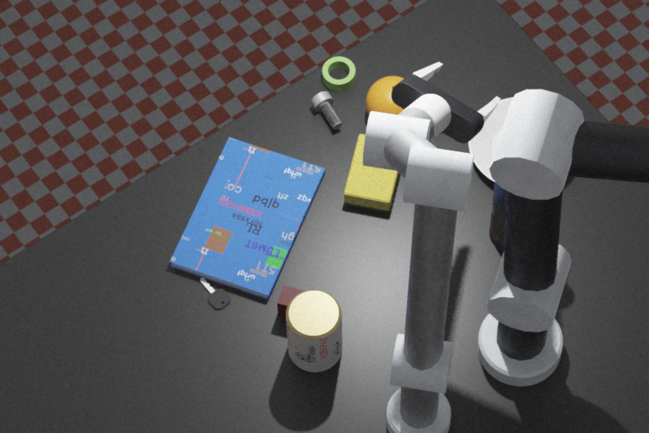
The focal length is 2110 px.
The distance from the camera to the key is 2.92 meters.
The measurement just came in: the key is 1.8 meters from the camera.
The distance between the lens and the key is 1.8 meters.
